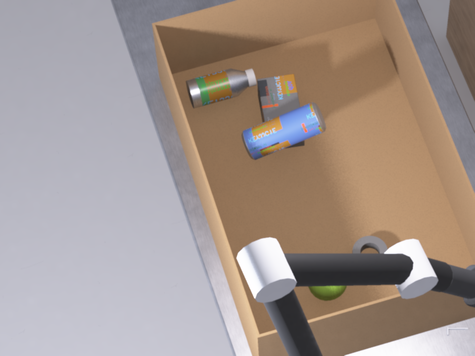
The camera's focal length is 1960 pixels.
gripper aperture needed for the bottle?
approximately 0.05 m

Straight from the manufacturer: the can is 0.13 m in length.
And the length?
0.13 m

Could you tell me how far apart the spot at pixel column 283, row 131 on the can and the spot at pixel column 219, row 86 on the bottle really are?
approximately 0.17 m

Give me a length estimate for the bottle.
approximately 0.11 m

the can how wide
approximately 0.05 m

